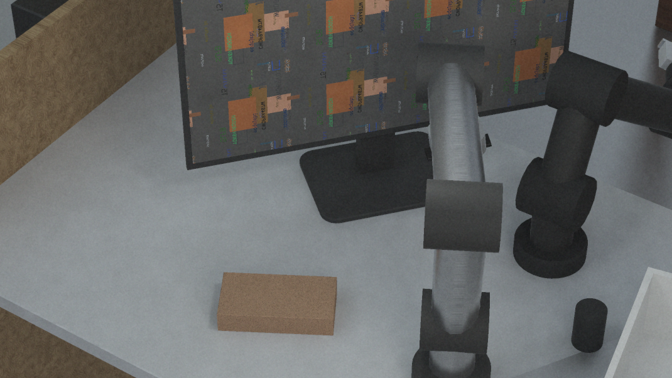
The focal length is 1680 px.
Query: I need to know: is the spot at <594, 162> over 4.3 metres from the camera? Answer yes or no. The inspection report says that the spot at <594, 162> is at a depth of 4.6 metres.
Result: yes
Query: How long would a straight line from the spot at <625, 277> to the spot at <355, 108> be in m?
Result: 0.53
